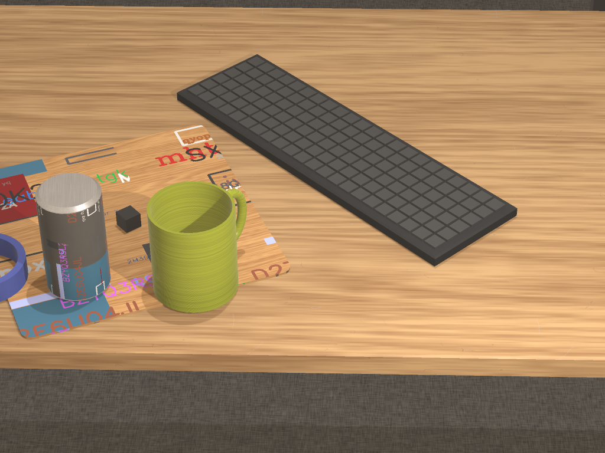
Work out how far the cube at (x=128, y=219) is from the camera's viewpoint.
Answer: 1.7 m
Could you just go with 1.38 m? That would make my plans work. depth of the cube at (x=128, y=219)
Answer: 1.7 m
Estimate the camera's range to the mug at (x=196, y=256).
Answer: 1.56 m
